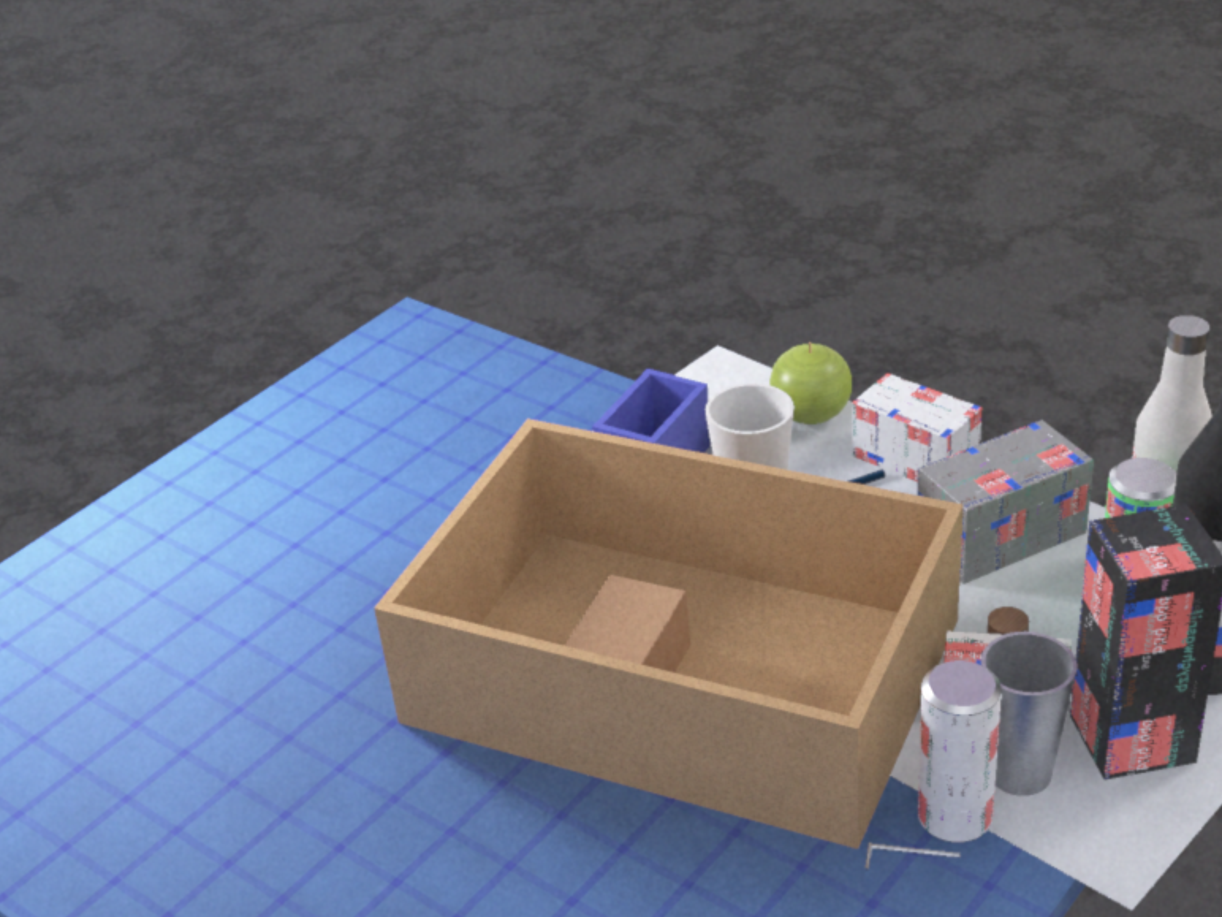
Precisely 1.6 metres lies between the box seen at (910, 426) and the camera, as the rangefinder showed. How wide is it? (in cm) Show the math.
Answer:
Depth = 160.0 cm (from the question)
Edges: (851, 409), (961, 449)
Size in pixels = √((961 - 851)² + (449 - 409)²) = 117 px
Focal length ≈ 1800 px
Real size = depth · size in pixels / focal length = 160.0 · 117 / 1800 = 10.4 cm
